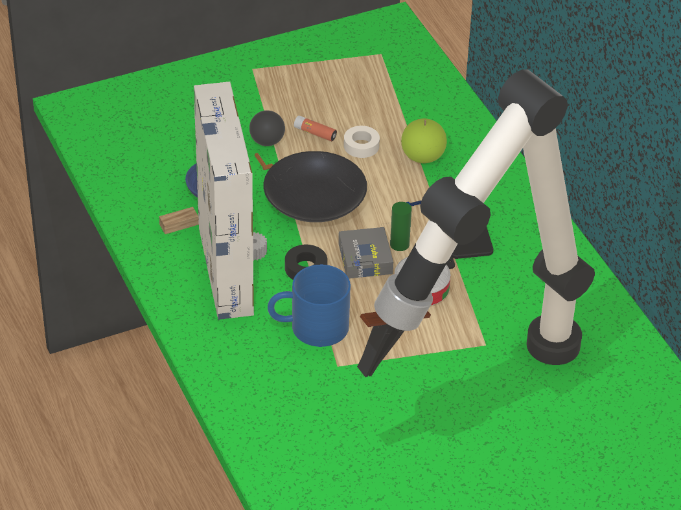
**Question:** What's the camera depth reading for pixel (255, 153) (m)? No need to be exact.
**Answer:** 3.3 metres from the camera.

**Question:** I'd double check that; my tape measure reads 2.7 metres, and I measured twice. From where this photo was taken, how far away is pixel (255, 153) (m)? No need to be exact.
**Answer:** Depth: 2.7 metres.

